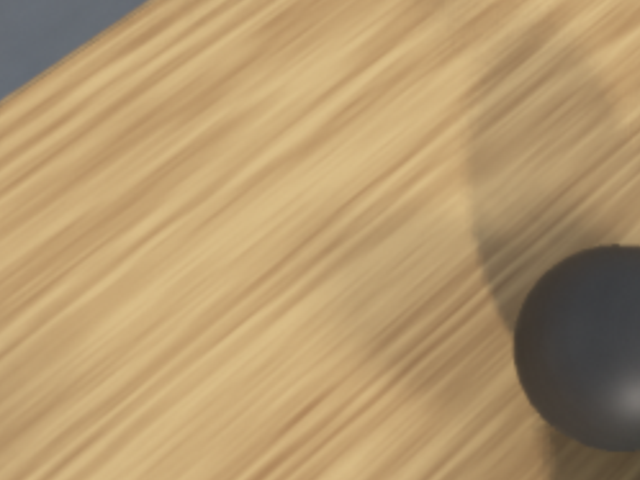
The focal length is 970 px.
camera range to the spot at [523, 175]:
21.3 centimetres
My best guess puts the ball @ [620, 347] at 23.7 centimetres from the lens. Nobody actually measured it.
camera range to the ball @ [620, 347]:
16.6 centimetres
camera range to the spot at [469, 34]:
21.9 centimetres
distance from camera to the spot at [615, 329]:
16.7 centimetres
